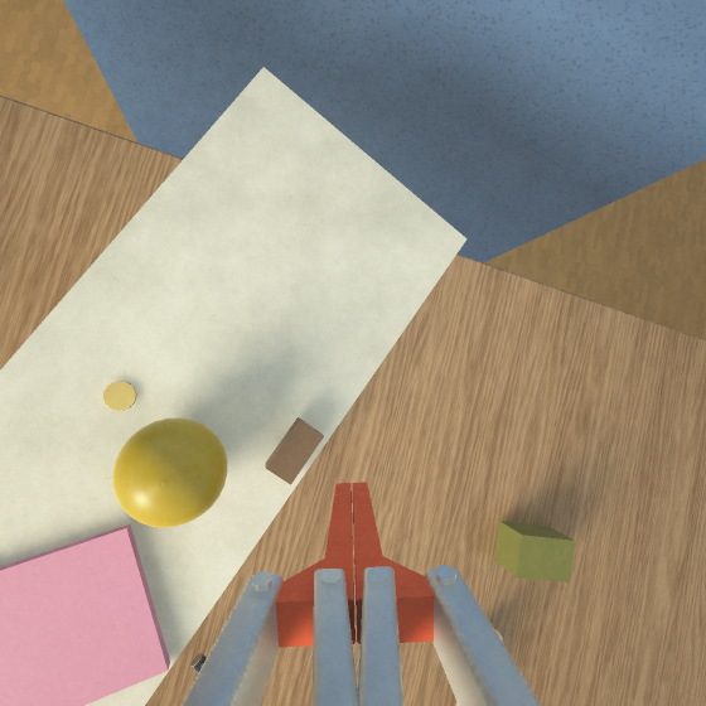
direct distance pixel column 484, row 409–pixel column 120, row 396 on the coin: 11in.
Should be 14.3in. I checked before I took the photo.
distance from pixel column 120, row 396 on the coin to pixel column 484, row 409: 14.3in.
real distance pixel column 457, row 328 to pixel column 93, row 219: 14.5in.
